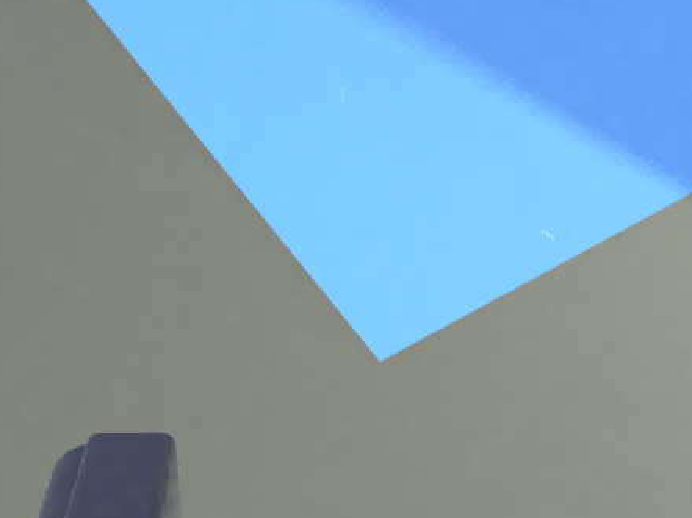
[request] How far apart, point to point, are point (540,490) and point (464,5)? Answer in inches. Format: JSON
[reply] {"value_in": 8}
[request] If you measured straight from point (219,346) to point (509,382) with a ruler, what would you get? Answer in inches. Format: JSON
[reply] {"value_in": 4.5}
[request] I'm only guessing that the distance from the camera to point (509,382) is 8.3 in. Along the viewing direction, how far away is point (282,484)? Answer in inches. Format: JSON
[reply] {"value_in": 17.4}
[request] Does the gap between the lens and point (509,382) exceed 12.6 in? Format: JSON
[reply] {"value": true}
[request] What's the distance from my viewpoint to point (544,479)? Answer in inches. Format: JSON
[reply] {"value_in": 16.9}
